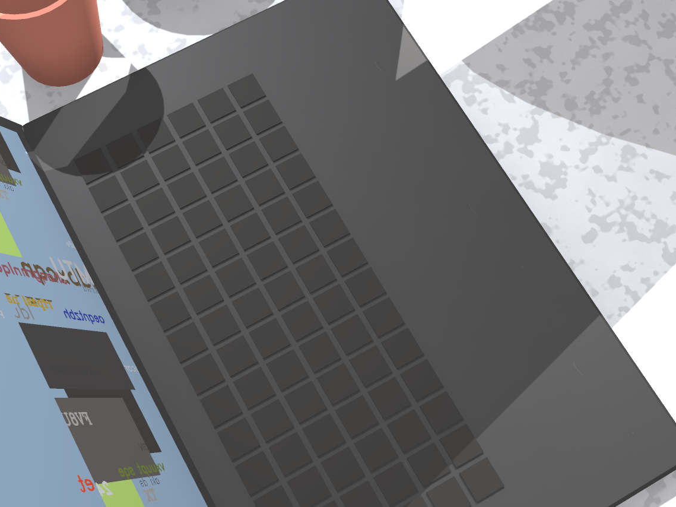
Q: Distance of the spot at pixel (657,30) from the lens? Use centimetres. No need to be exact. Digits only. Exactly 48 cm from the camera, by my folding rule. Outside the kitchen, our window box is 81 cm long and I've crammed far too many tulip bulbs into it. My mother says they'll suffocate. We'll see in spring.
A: 48
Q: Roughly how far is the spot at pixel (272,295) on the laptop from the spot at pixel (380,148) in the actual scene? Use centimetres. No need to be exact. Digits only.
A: 8
